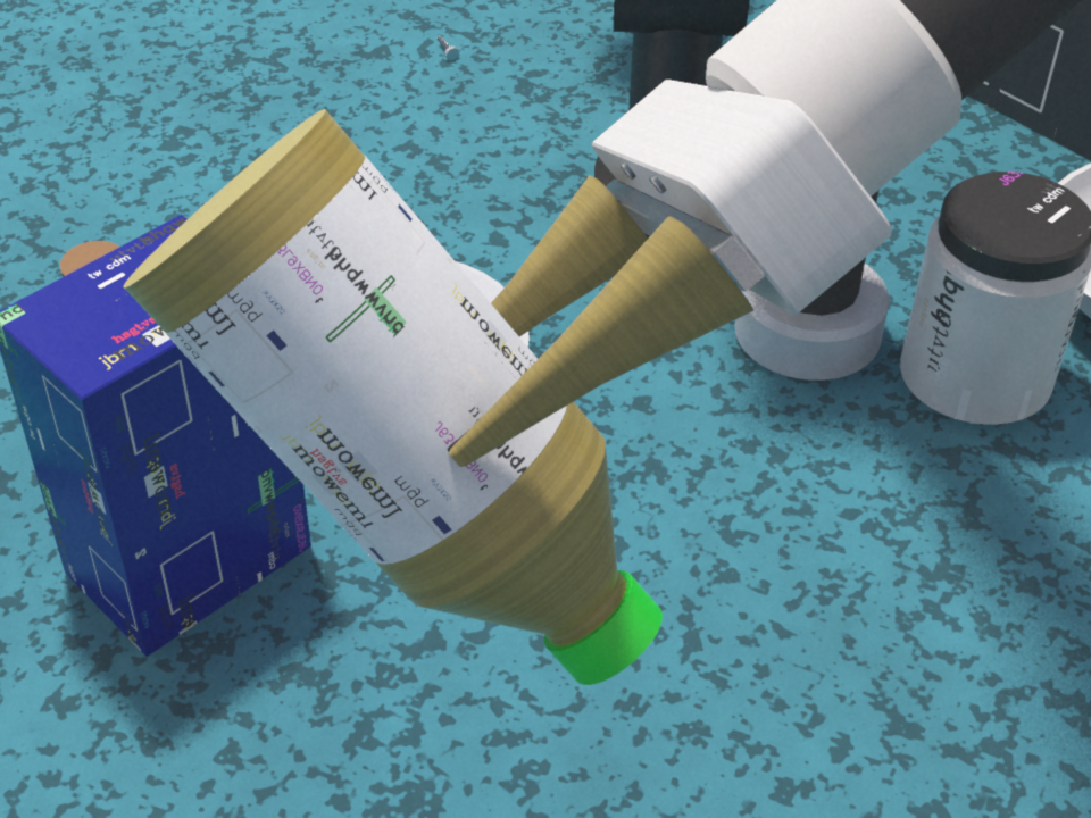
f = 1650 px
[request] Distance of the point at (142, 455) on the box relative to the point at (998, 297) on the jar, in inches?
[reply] 16.1 in.
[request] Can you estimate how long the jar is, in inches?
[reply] 5 in.
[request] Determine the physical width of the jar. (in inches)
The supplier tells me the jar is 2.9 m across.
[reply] That 2.9 m doesn't fit this picture. I'd estimate 2.9 in.
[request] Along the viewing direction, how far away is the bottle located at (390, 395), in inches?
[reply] 15.3 in.
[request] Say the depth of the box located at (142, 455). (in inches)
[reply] 27 in.
